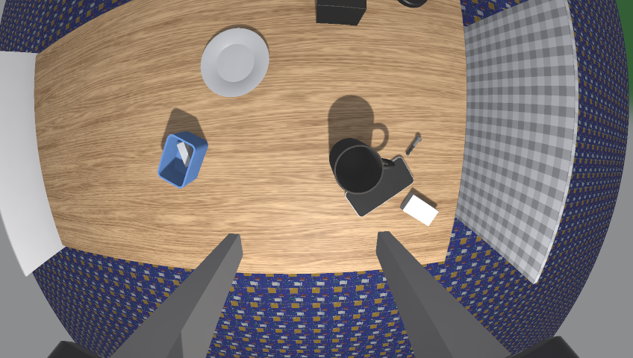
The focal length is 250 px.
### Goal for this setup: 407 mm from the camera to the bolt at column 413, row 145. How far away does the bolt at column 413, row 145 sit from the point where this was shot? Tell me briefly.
519 mm from the camera.

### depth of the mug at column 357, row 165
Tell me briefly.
Maybe 535 mm.

